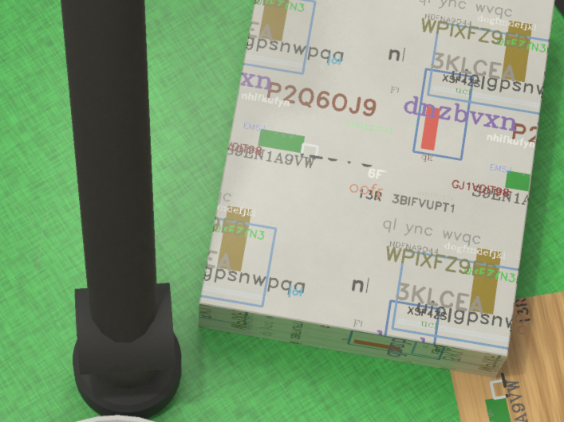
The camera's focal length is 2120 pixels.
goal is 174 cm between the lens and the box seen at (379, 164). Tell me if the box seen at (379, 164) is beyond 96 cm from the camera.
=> Yes.
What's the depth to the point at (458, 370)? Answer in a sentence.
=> That's 145 cm.
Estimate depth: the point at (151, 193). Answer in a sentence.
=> The depth is 121 cm.
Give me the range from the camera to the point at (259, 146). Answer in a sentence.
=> It's about 144 cm away.
